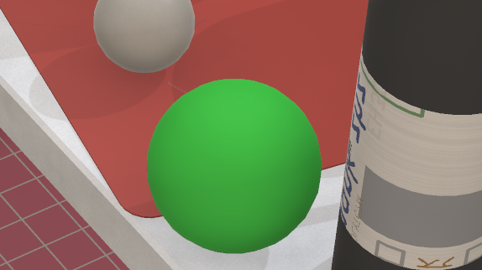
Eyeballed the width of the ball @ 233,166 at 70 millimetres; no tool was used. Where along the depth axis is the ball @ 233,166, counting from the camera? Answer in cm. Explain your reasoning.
Real span ≈ 6.5 cm
Edges: (156, 127), (311, 204)
Apparent span = √((311 − 156)² + (204 − 127)²) = 173 px
Focal length ≈ 1950 px
Distance from the camera = focal length × real span ÷ apparent span = 1950 × 6.5 ÷ 173 = 73.3 cm
